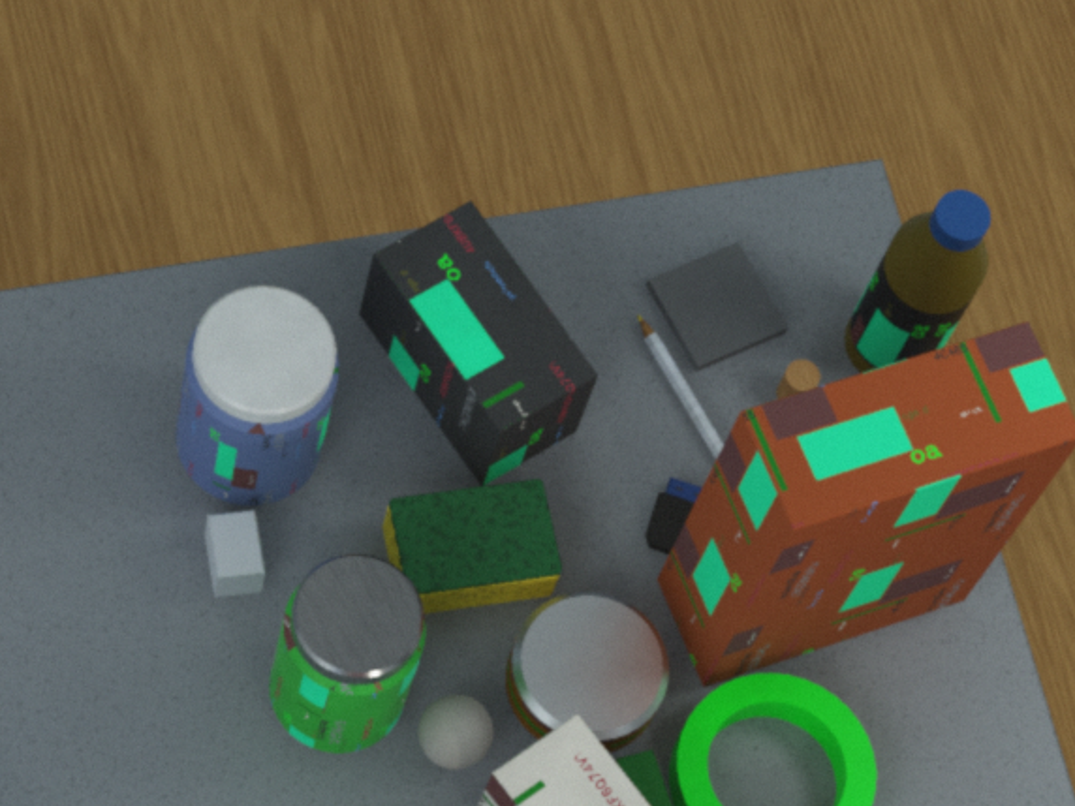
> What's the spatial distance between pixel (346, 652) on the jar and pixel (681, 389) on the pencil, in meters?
About 0.31 m apart.
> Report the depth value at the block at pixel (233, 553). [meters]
Roughly 1.86 m from the viewpoint.
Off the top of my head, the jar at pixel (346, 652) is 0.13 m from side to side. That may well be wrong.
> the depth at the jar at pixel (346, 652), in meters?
1.75 m or so.
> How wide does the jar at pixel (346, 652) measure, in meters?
Looks like 0.07 m.
